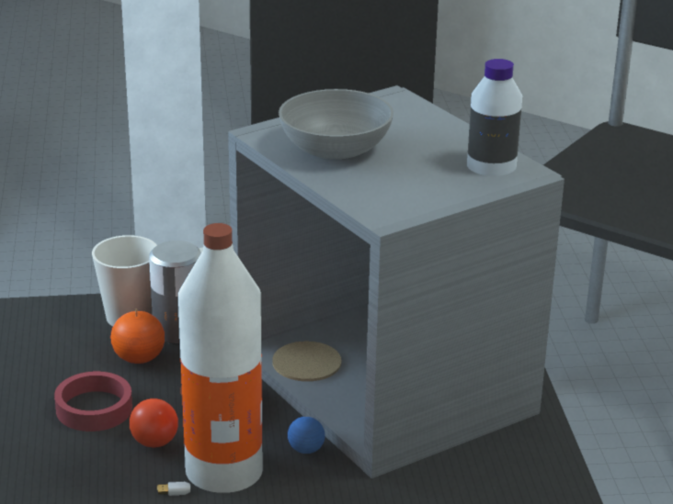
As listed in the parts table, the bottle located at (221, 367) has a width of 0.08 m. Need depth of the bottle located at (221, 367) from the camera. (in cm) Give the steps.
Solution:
Real size ≈ 8.0 cm (your figure)
Opposite edges: (181, 358), (260, 357)
Size in pixels = √((260 − 181)² + (358 − 357)²) = 79 px
Focal length ≈ 1540 px
Depth = focal length × real size ÷ size in pixels = 1540 × 8.0 ÷ 79 = 155.9 cm
